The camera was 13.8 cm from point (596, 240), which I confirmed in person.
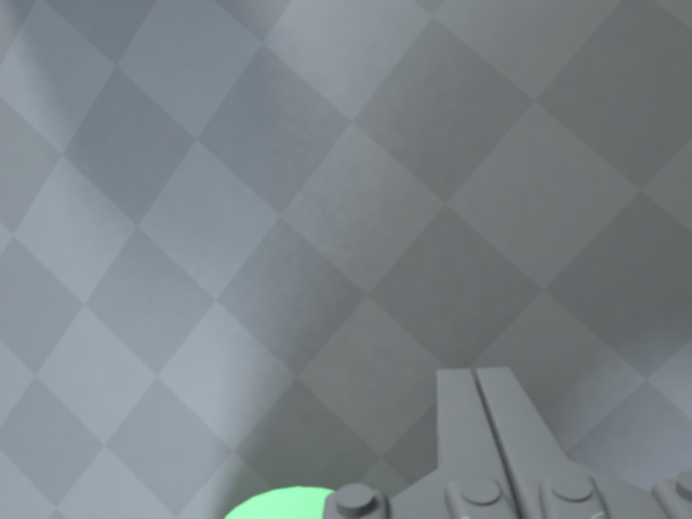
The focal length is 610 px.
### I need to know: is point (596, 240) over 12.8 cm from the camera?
yes

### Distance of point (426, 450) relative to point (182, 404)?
around 7.3 cm

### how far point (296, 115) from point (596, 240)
around 8 cm

